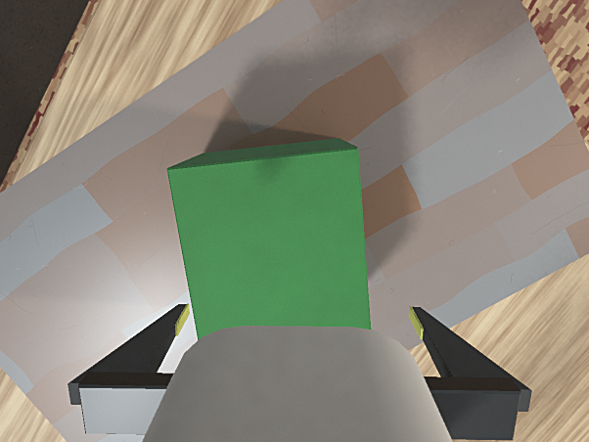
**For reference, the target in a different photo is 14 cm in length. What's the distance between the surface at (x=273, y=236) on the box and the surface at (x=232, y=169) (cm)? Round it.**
4 cm.

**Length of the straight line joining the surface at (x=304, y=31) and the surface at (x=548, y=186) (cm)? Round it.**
19 cm.

